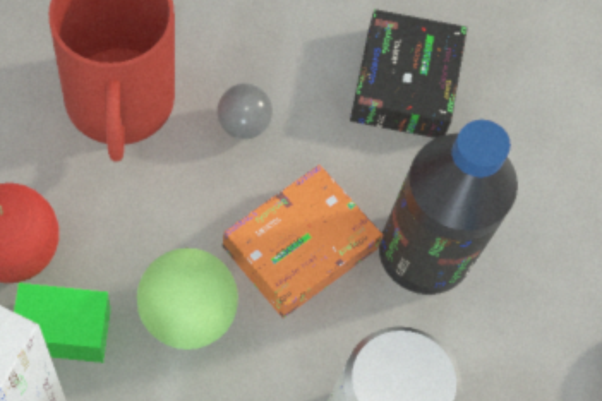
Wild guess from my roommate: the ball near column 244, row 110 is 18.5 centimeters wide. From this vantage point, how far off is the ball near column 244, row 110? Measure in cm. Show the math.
Real size: about 3.7 cm
Edges: (218, 111), (271, 111)
Apparent size = 271 - 218 = 53 px
Focal length: about 1110 px
Depth = focal length * real size / apparent size = 1110 * 3.7 / 53 = 77.5 cm
